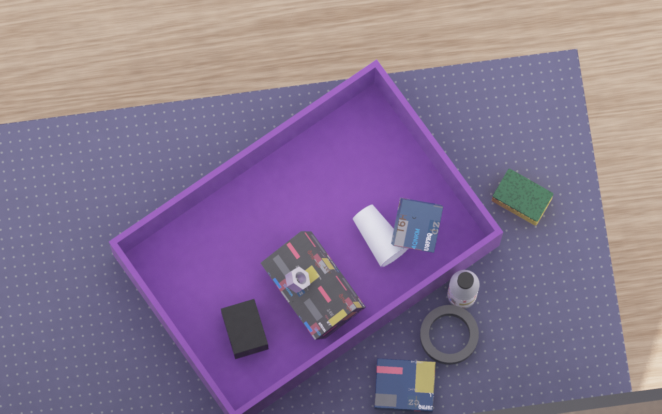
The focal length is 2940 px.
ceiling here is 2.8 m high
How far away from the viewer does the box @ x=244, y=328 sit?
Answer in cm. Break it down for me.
Real size ≈ 9.6 cm
Endpoints: (237, 304), (252, 353)
Size in the image = √((252 − 237)² + (353 − 304)²) = 51 px
Depth = focal length × real size / size in the image = 2940 × 9.6 / 51 = 553.4 cm
